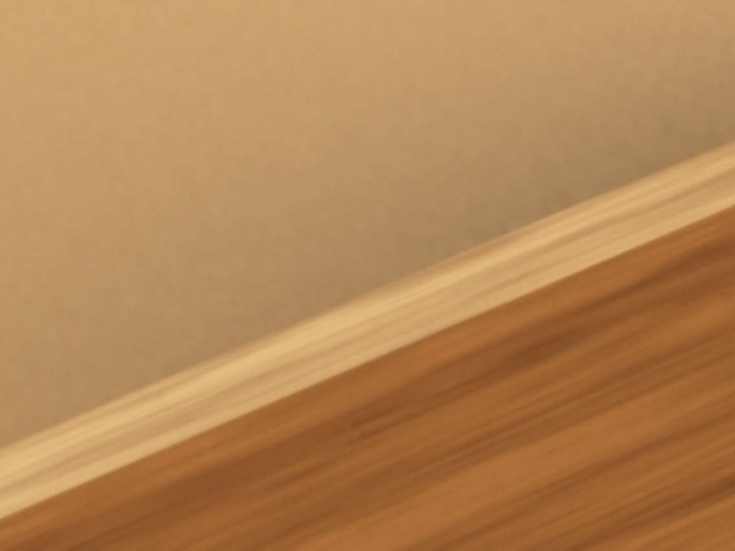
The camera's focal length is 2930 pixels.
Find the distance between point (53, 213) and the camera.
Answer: 603 mm.
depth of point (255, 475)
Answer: 517 mm.
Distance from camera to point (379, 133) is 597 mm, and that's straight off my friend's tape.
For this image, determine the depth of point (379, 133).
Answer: 597 mm.
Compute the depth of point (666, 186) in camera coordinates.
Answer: 546 mm.
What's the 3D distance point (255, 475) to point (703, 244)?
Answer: 93 mm.
